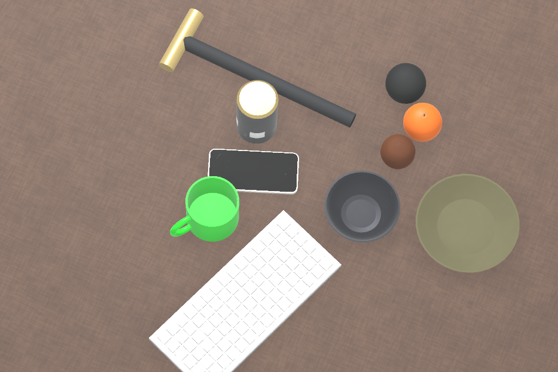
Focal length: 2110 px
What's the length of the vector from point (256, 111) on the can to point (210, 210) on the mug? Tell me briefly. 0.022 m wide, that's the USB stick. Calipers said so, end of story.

Just about 0.19 m.

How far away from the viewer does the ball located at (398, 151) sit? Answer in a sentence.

It's roughly 3.39 m from the lens.

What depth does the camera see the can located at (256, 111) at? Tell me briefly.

Looks like 3.34 m.

